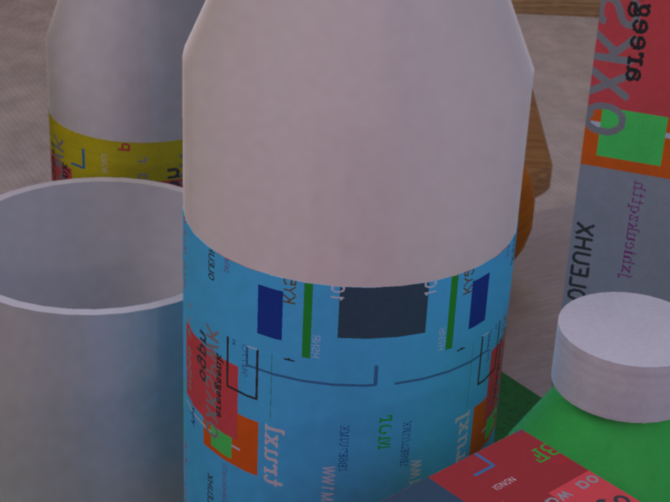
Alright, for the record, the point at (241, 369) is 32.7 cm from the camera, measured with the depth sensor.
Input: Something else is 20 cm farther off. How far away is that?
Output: 52.7 cm
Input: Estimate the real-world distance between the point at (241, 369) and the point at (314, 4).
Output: 8.3 cm
